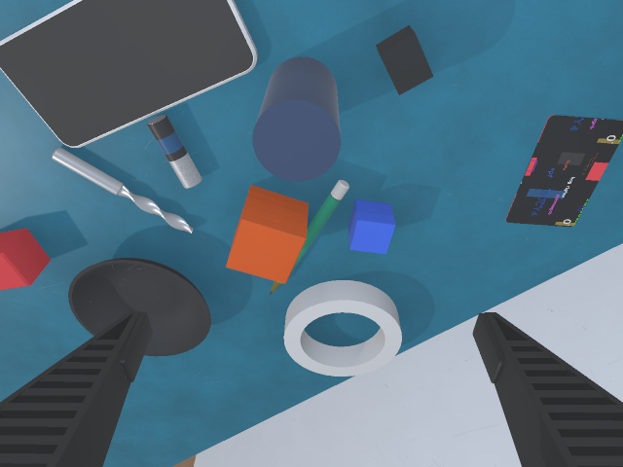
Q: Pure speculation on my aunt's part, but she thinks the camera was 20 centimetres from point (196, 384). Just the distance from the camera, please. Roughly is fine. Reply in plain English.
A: Point (196, 384) has a depth from the camera of 47 centimetres.
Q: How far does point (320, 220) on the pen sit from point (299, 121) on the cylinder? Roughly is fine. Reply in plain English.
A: Straight-line distance, point (299, 121) on the cylinder to point (320, 220) on the pen: 12 centimetres.
